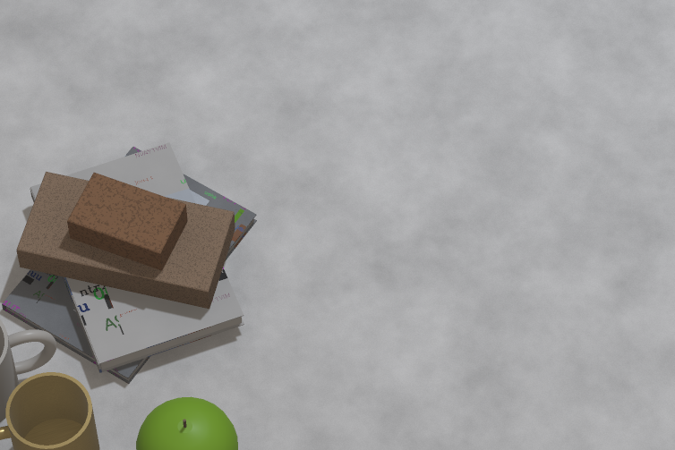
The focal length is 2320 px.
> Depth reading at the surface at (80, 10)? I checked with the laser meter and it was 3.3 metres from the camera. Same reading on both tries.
3.3 metres
